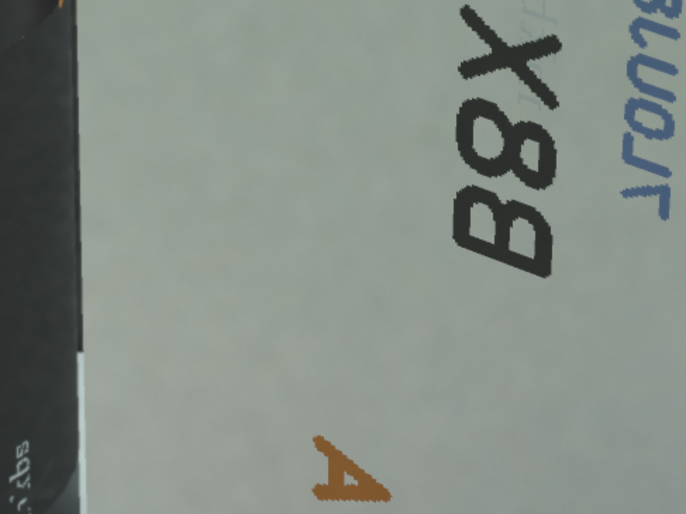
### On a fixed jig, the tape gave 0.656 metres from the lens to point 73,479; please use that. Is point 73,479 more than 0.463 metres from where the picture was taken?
Yes.

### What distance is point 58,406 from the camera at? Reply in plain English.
Point 58,406 is at a depth of 0.642 metres.

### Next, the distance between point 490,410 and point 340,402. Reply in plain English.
The vector from point 490,410 to point 340,402 has a length of 0.023 metres.

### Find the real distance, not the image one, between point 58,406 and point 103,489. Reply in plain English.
Taking depth into account, point 58,406 and point 103,489 are 0.084 metres apart.

